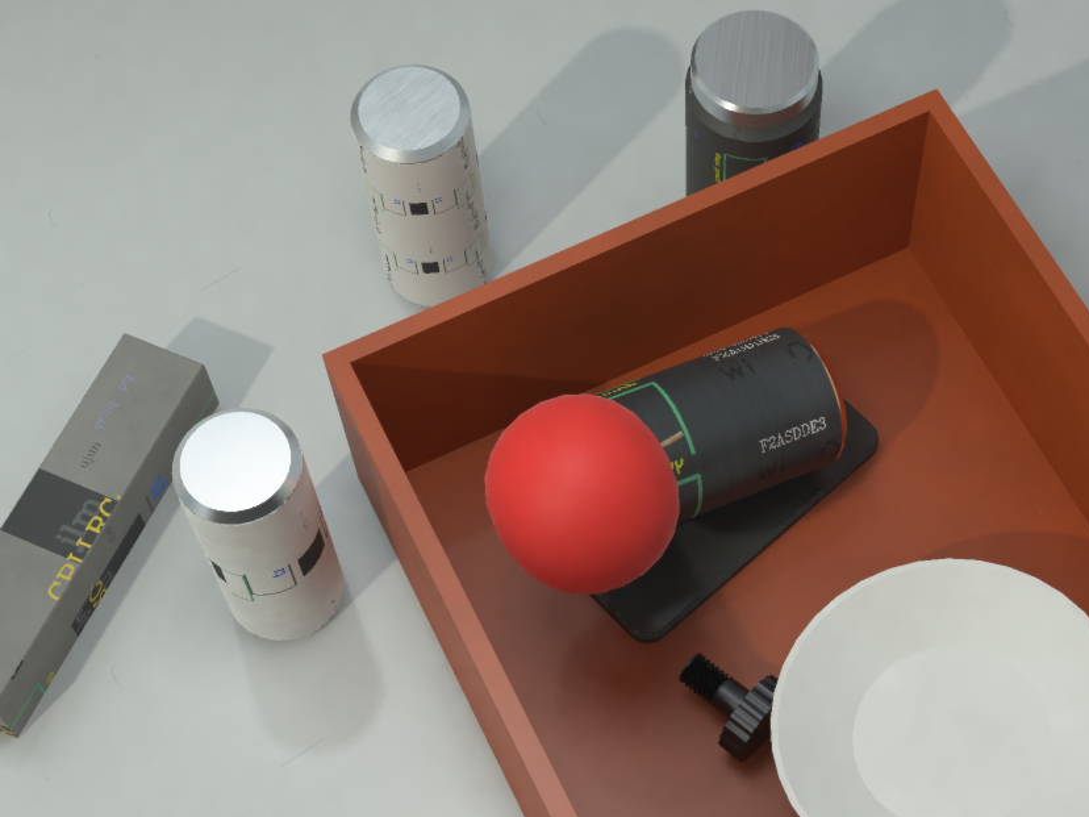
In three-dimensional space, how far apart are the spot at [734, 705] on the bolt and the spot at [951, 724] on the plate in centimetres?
9.3 centimeters.
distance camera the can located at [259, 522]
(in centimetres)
93.1 centimeters.
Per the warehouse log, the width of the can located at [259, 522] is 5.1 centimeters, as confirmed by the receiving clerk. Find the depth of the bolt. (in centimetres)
99.2 centimeters.
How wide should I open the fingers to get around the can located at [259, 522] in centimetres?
5.1 centimeters.
